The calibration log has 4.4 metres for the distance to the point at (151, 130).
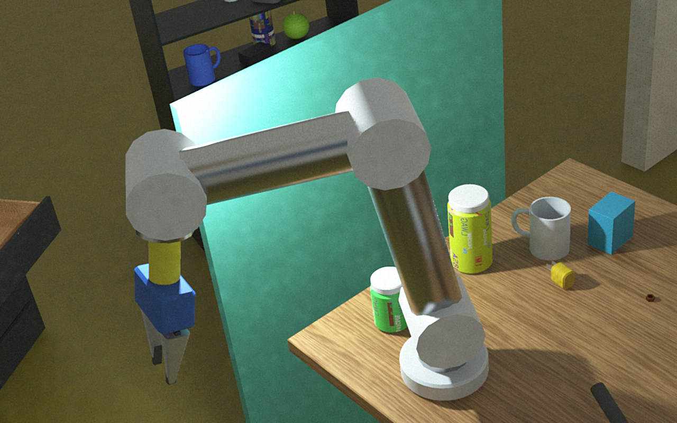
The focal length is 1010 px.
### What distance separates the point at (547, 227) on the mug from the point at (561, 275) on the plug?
0.1 metres

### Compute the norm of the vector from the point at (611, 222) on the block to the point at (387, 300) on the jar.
0.5 metres

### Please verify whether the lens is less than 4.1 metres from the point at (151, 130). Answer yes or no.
no

